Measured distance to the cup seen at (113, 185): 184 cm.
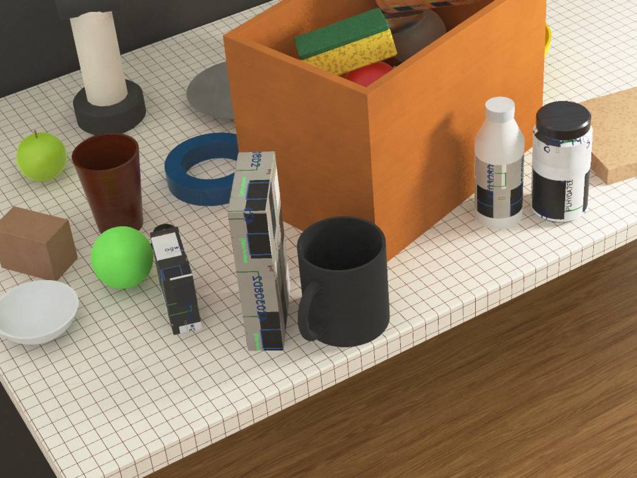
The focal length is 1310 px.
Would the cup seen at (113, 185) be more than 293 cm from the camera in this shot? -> no
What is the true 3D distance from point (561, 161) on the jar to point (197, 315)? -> 54 cm
